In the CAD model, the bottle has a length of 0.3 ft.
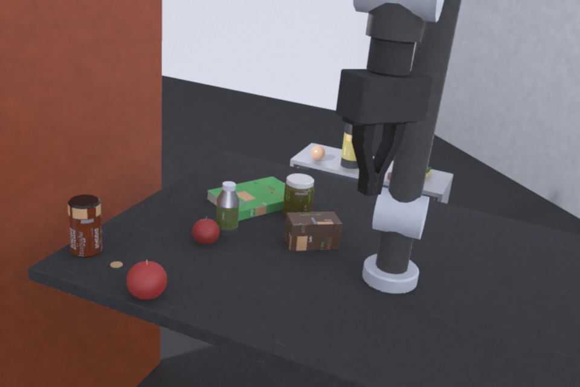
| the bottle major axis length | 0.3 ft |
